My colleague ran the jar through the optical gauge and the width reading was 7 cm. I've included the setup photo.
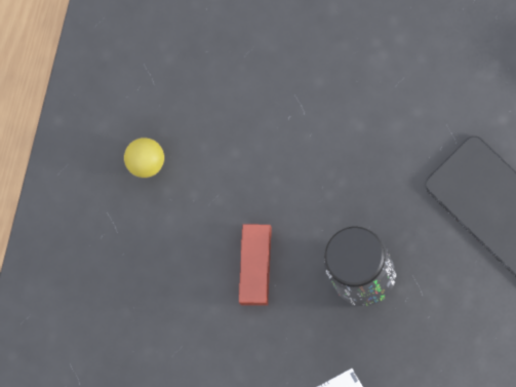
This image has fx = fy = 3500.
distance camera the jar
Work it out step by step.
Physical size = 7.0 cm (from the question)
Opposite edges: (331, 280), (388, 251)
Size in the image = √((388 - 331)² + (280 - 251)²) = 64 px
Distance from the camera = focal length · physical size / size in the image = 3500 · 7.0 / 64 = 382.8 cm
